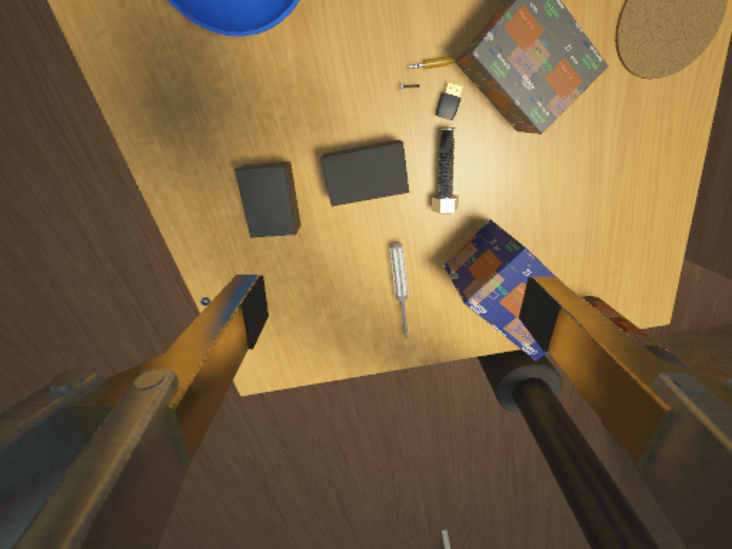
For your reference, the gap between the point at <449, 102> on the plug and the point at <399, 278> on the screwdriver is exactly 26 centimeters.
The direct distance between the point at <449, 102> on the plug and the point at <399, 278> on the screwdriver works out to 26 centimeters.
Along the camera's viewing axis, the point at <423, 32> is 42 centimeters out.
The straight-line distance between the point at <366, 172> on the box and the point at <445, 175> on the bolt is 11 centimeters.
